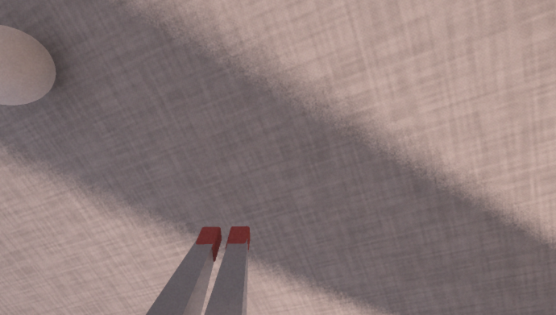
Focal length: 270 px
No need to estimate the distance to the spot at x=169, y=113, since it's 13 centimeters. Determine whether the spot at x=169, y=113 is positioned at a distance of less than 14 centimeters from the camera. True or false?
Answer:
True.
